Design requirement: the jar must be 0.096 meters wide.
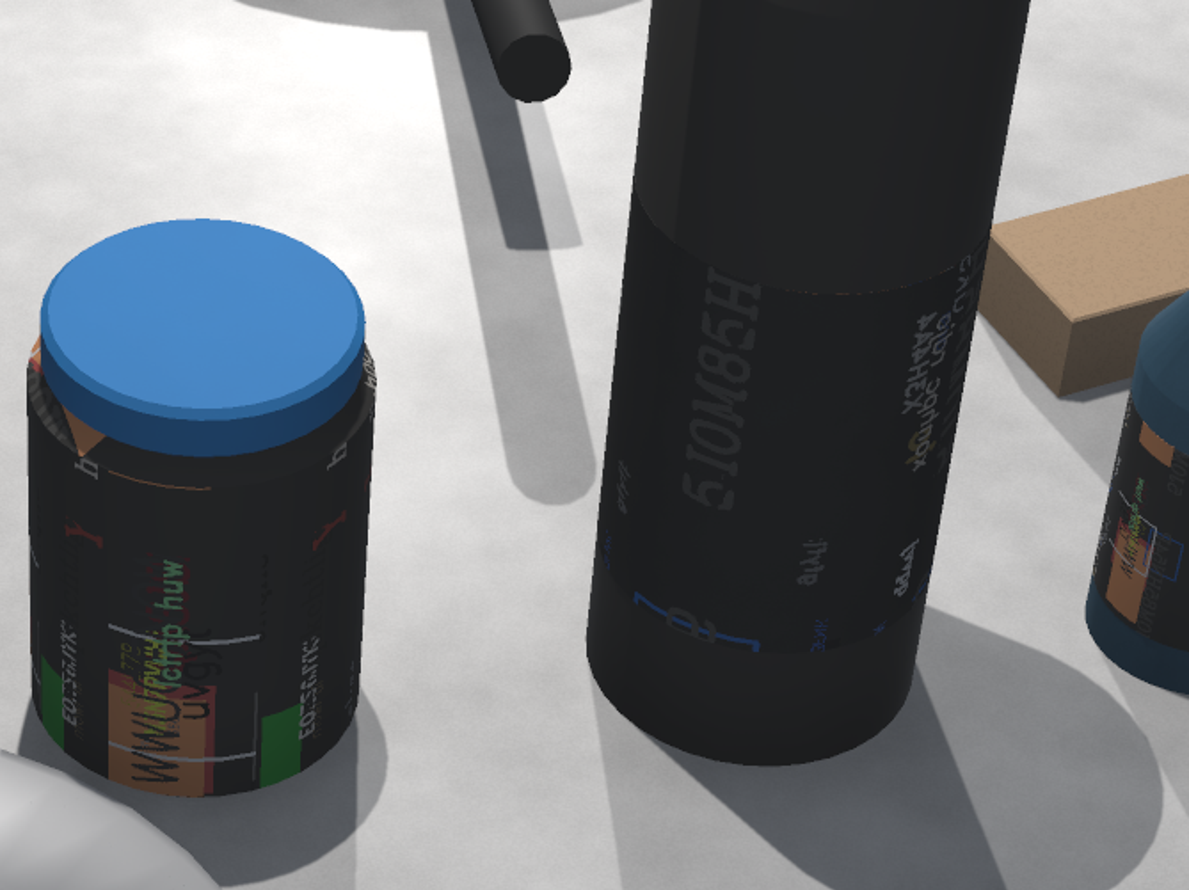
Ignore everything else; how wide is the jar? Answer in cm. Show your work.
Depth ≈ 103.5 cm
Opposite edges: (29, 508), (368, 508)
Span in pixels = 368 − 29 = 339 px
Focal length ≈ 4180 px
Physical span = depth × span in pixels ÷ focal length = 103.5 × 339 ÷ 4180 = 8.4 cm
